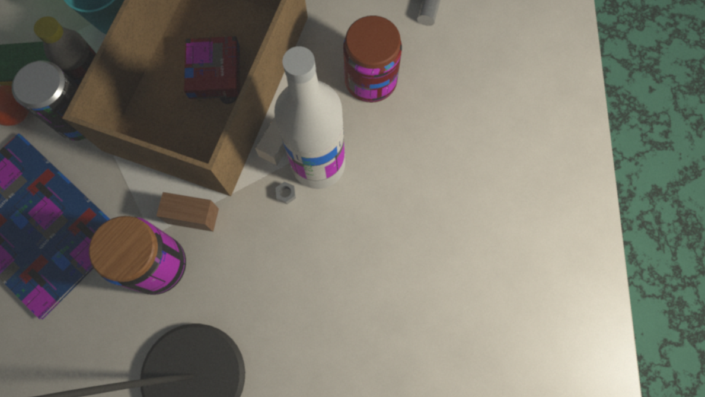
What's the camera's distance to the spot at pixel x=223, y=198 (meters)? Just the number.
0.838
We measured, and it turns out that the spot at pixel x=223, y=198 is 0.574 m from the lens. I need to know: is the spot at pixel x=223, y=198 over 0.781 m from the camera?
nope
